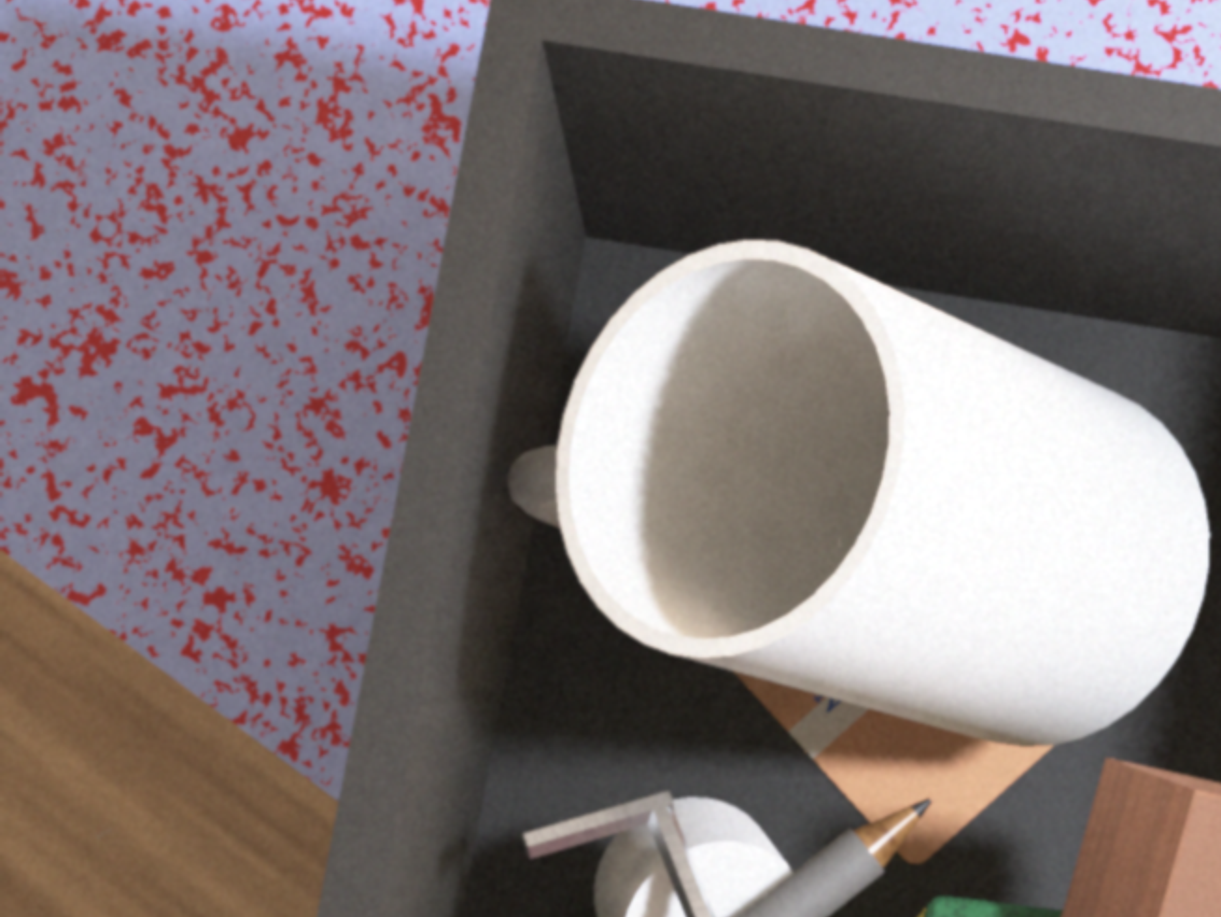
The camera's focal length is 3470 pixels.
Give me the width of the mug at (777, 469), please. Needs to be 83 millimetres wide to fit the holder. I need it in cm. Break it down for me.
Distance from the camera ≈ 58.5 cm
Edges: (787, 684), (956, 320)
Span in the image = √((956 - 787)² + (684 - 320)²) = 401 px
Real span = distance from the camera · span in the image / focal length = 58.5 · 401 / 3470 = 6.8 cm
